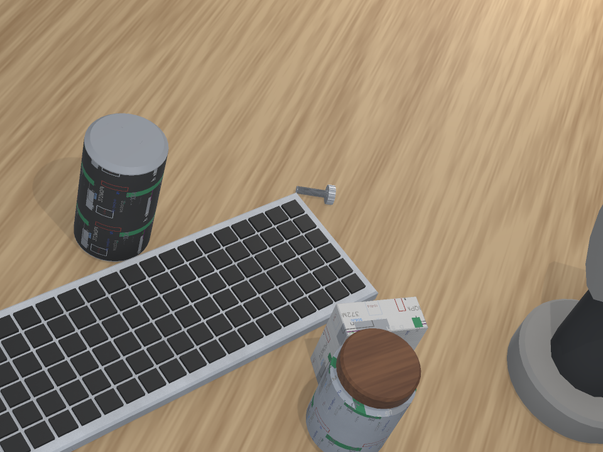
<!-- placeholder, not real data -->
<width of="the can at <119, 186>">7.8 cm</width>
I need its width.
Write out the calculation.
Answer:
Distance ~ 80.8 cm
Opposite edges: (79, 179), (158, 195)
Size in pixels = sqrt((158 - 79)**2 + (195 - 179)**2) = 81 px
Focal length ~ 1000 px
Real size = distance * size in pixels / focal length = 80.8 * 81 / 1000 = 6.5 cm
